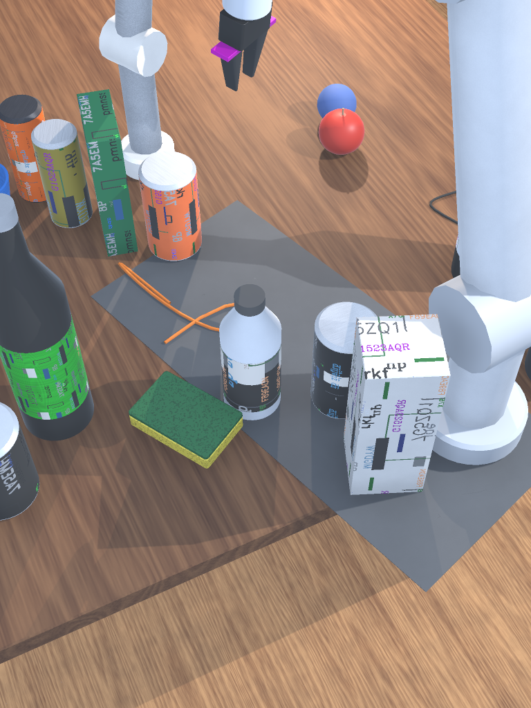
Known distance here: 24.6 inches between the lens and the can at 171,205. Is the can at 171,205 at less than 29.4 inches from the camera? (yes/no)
Yes
